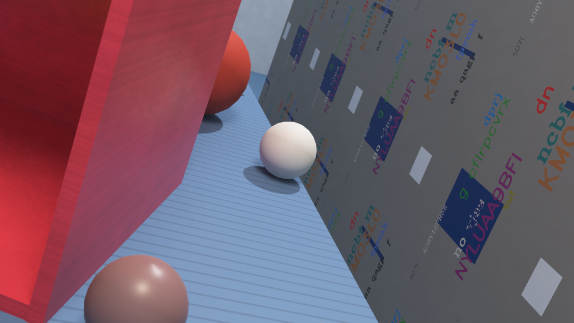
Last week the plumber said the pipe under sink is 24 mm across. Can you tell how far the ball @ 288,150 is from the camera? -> 452 mm
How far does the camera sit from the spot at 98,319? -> 223 mm
